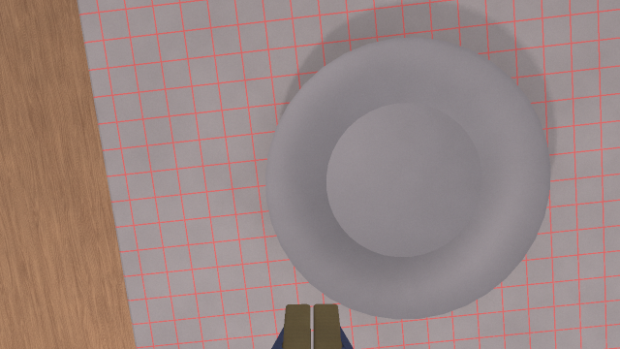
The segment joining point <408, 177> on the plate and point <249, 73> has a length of 0.127 meters.
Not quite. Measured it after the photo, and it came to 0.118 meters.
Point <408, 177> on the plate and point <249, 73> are 0.118 meters apart.
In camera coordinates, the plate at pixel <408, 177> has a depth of 0.268 meters.
